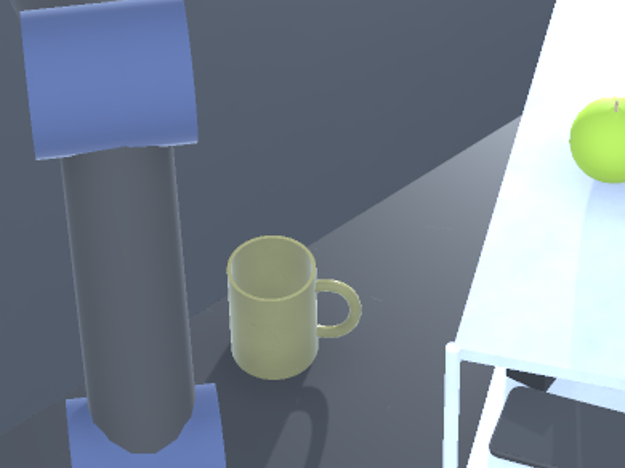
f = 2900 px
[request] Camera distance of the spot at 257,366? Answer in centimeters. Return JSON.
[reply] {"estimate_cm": 239}
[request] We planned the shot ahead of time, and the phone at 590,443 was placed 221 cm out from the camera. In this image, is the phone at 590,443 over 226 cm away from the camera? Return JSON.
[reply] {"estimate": false}
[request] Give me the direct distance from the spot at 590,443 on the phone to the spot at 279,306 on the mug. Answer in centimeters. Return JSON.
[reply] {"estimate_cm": 26}
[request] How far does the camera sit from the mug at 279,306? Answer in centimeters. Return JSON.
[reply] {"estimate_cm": 222}
